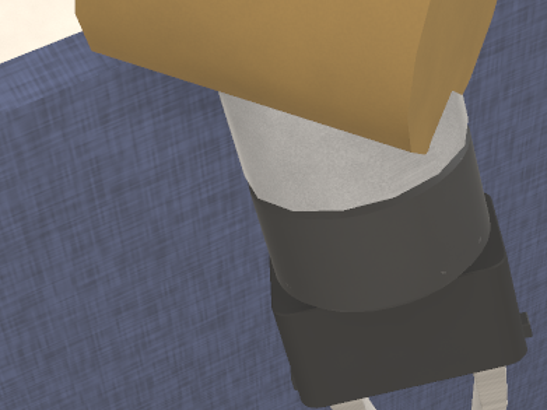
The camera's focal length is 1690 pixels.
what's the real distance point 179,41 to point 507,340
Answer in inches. Measured in 3D, the distance from point 179,41 to point 507,340 is 6.1 inches.
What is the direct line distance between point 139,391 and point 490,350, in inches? The 3D distance between point 139,391 and point 490,350 comes to 7.8 inches.
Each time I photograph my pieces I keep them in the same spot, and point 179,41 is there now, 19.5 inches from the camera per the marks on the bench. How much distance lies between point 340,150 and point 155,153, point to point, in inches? A string stretched from point 340,150 to point 155,153 would measure 4.2 inches.
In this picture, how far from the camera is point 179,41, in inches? Along the camera's viewing axis, point 179,41 is 19.5 inches out.
